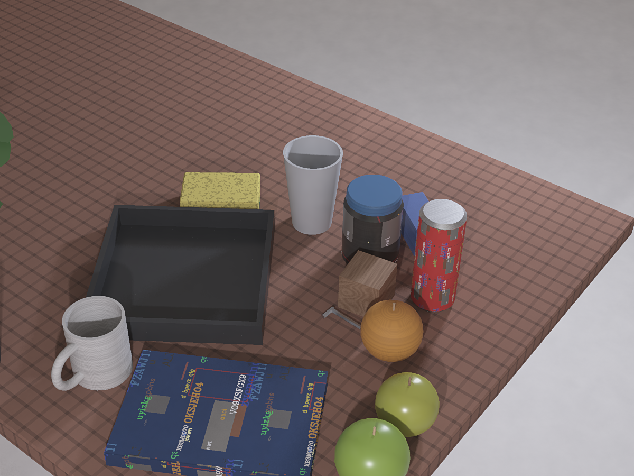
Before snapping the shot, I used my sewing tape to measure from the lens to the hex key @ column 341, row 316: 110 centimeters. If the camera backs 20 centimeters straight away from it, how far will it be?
130 centimeters
